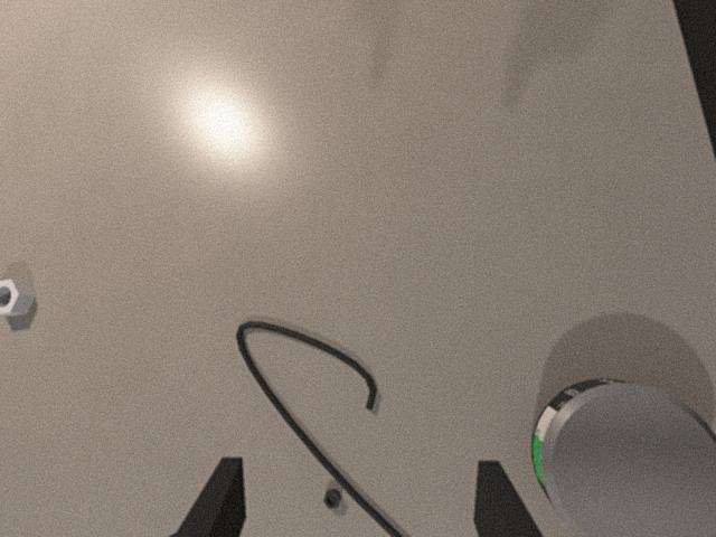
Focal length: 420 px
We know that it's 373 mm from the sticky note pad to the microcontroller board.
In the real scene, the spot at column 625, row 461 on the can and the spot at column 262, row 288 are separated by 232 mm, point to point.
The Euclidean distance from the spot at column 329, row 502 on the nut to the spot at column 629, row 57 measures 342 mm.
